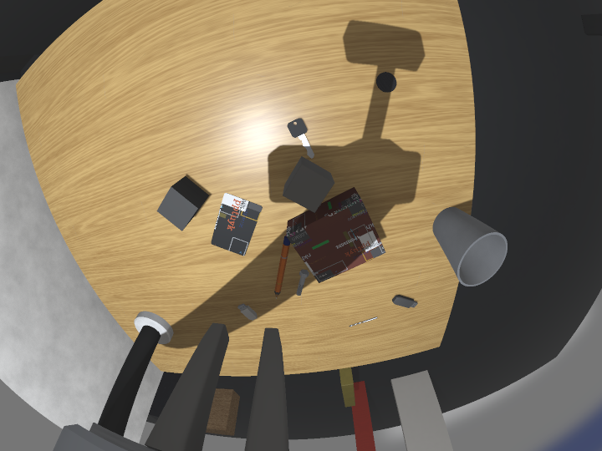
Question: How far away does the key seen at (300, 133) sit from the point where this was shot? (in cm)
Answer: 27.8 cm.

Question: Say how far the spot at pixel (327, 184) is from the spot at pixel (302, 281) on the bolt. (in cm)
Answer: 16.6 cm.

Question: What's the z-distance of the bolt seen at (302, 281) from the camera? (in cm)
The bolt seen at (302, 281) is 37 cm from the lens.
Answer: 37 cm.

